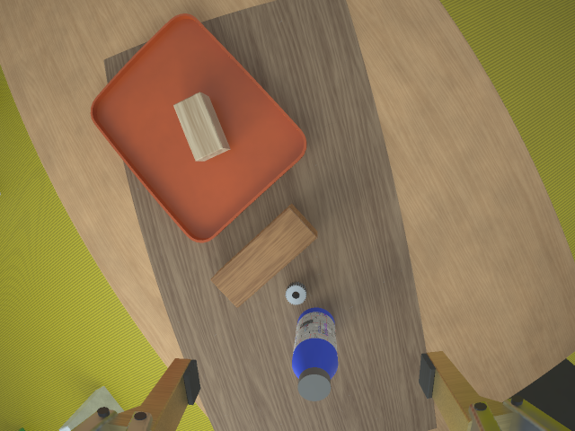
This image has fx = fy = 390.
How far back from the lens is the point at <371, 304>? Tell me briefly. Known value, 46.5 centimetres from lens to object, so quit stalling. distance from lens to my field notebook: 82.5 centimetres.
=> It's 46.5 centimetres away.
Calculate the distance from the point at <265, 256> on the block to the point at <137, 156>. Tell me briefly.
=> 20.5 centimetres
